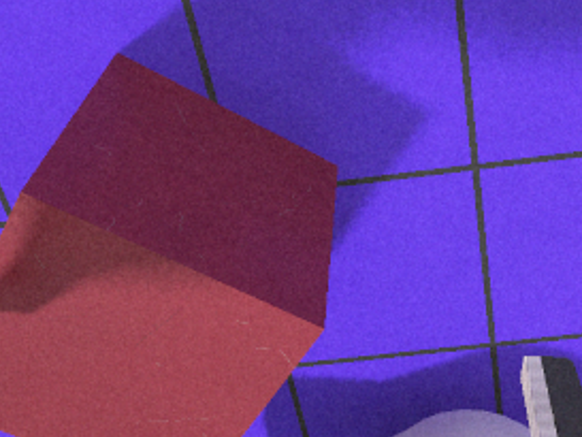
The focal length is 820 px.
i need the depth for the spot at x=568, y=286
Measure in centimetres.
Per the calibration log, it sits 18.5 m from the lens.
Roughly 18.5 cm. The 18.5 m figure must have the wrong number or unit.
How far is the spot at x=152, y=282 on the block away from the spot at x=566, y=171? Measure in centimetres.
9 cm
